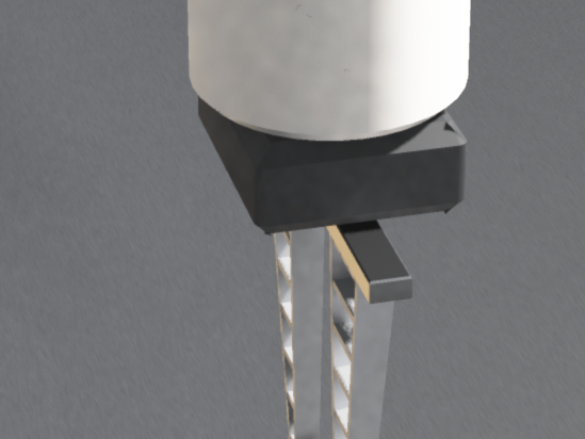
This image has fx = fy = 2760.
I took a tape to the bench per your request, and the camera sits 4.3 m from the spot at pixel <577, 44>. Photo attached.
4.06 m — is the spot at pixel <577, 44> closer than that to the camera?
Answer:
No.
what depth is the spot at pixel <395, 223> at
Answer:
3.778 m.
